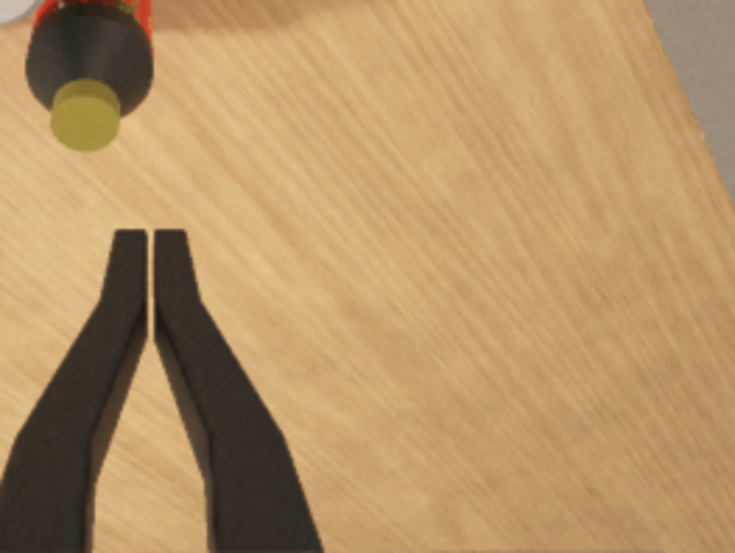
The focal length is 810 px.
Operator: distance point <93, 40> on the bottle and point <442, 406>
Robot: It's about 52.4 cm.
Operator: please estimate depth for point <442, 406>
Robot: Roughly 77.9 cm.
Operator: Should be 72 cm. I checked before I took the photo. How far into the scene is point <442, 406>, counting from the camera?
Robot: 72 cm.
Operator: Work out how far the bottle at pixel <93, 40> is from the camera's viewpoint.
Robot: It's 30.7 cm away.
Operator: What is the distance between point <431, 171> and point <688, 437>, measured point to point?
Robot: It comes to 40.6 cm.
